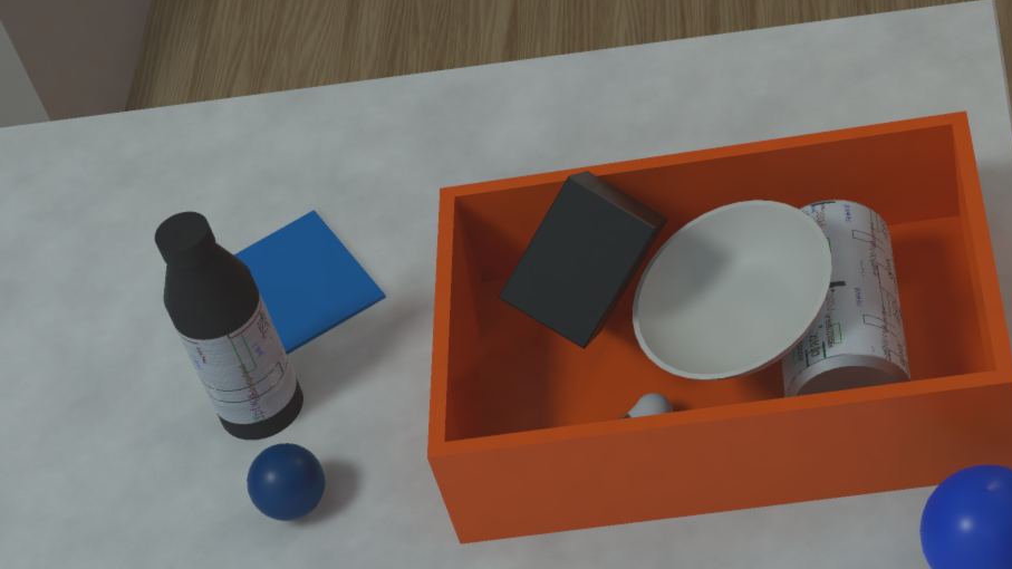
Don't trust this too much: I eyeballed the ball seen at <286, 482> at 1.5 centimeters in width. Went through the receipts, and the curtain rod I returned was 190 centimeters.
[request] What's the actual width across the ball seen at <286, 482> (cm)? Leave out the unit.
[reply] 4.2
